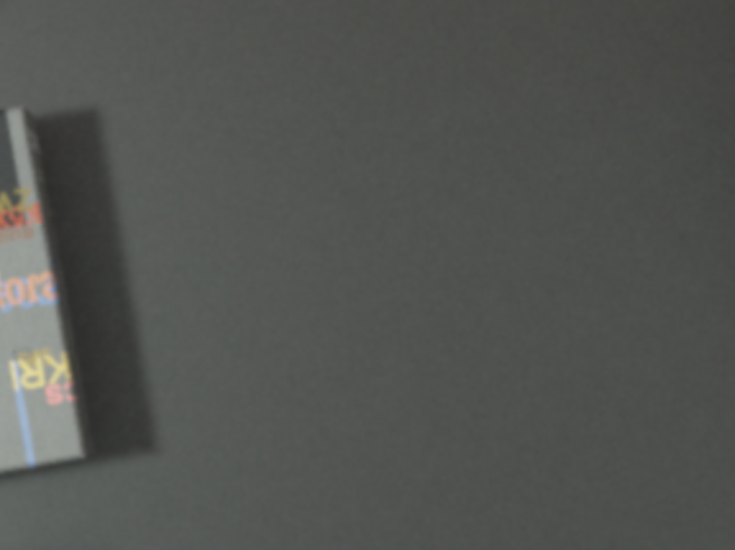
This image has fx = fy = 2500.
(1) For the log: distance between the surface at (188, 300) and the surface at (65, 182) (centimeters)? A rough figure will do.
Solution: 4 cm
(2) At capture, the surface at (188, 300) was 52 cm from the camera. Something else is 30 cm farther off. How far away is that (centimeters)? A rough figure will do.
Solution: It works out to 82 cm.
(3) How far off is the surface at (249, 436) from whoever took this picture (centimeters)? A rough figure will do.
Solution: The depth is 52 cm.
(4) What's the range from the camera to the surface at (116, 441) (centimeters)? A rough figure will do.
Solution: 52 cm from the camera.
